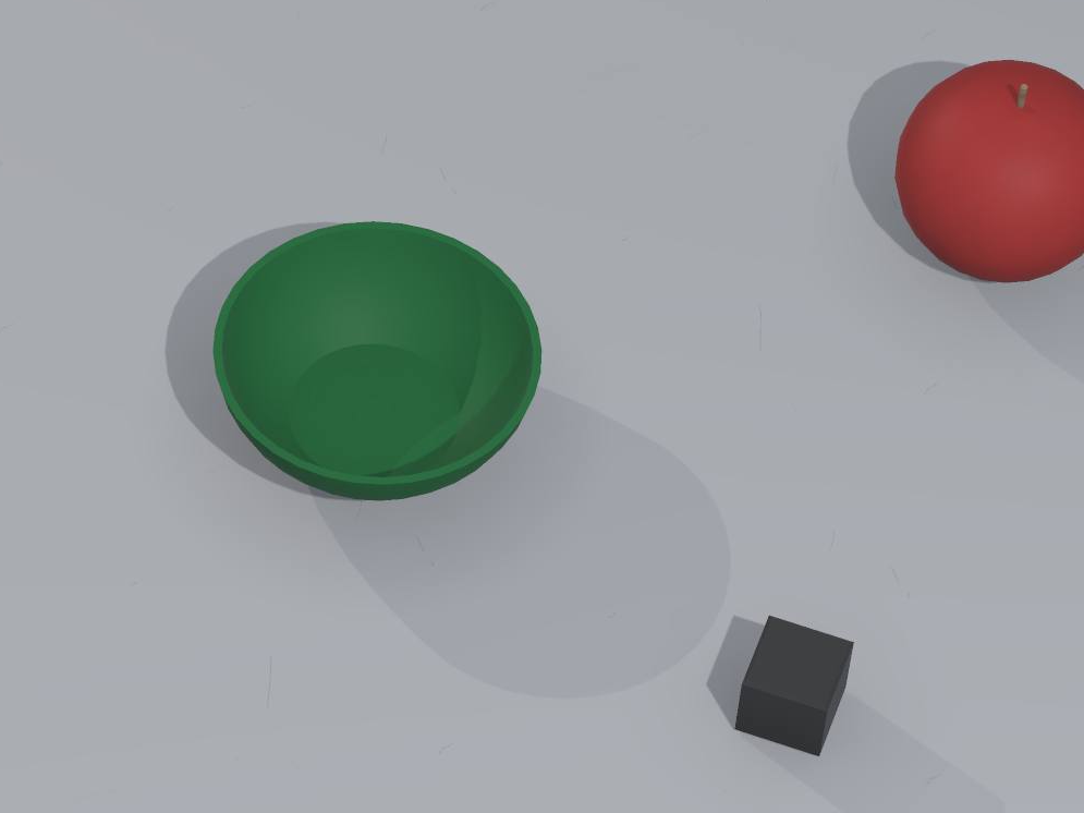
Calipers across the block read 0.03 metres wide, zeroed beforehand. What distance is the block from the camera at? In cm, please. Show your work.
True size = 3.0 cm (from the question)
Endpoints: (747, 670), (839, 700)
Size in the image = sqrt((839 - 747)^2 + (700 - 670)^2) = 97 px
Focal length: about 5590 px
Depth = focal length * true size / size in the image = 5590 * 3.0 / 97 = 172.9 cm
